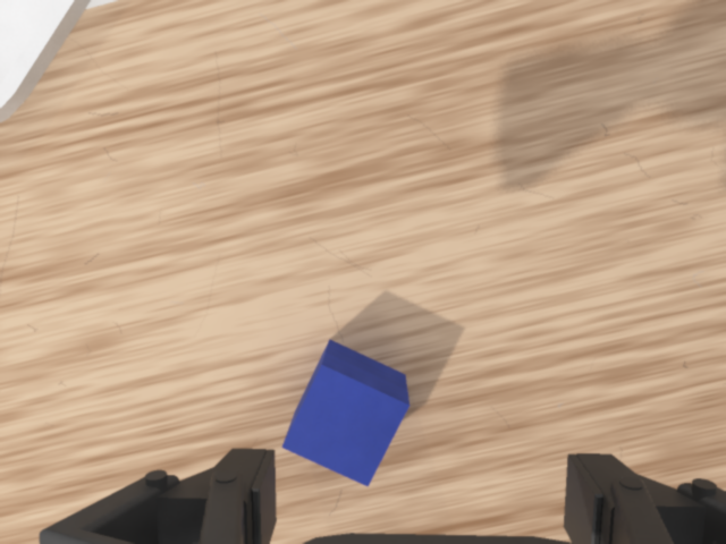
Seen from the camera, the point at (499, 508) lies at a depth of 286 mm.
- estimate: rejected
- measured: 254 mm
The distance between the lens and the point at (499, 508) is 254 mm.
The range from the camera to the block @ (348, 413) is 213 mm.
